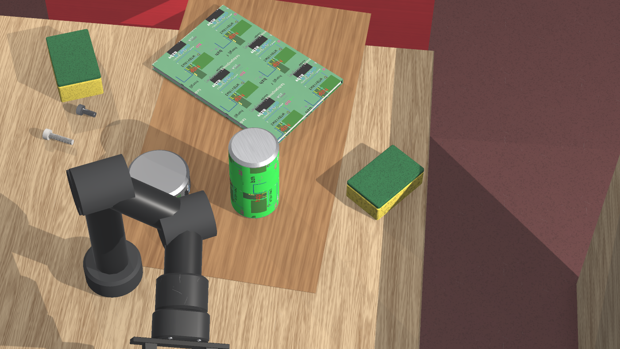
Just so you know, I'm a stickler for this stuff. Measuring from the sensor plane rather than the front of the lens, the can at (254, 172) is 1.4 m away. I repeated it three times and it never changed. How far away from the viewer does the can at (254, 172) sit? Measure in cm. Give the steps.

Distance from the camera = 140.0 cm (as stated)
Answer: 140.0 cm
